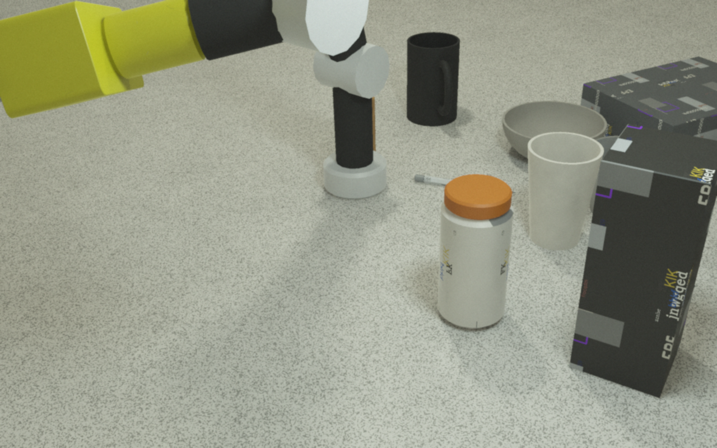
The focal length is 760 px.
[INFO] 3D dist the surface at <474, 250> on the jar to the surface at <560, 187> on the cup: 16 cm.
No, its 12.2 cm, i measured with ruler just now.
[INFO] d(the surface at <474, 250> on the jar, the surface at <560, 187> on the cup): 12.2 cm.
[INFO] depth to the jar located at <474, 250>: 49.3 cm.
